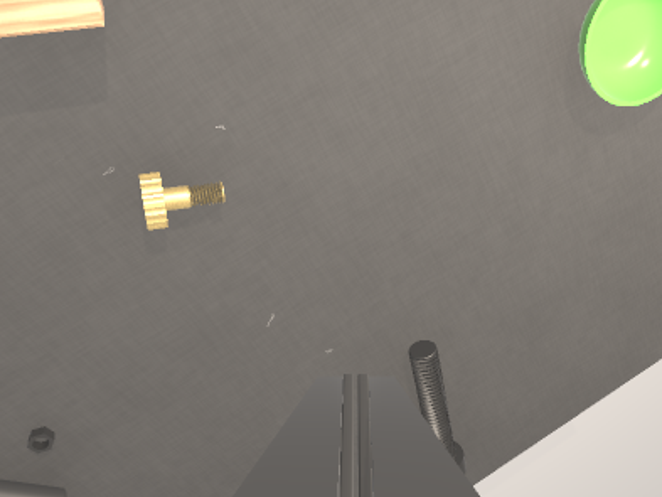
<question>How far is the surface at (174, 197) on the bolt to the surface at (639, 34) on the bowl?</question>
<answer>296mm</answer>
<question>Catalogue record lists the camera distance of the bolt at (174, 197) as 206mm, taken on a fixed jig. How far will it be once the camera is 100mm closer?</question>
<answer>106mm</answer>
